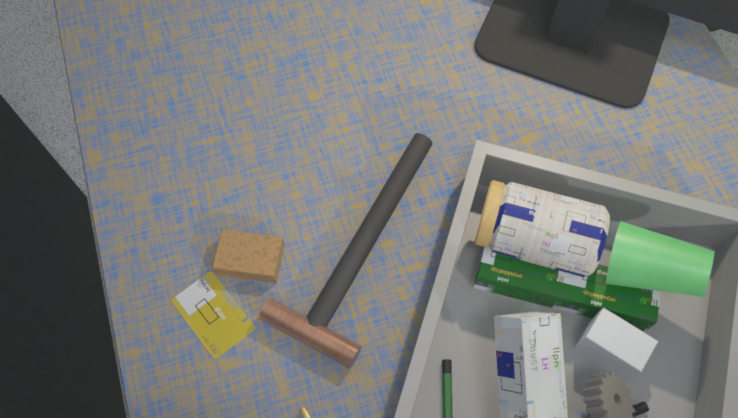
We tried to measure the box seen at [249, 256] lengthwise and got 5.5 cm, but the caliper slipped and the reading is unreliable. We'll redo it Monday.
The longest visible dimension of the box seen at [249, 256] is 7.2 cm.
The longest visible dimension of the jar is 11.9 cm.
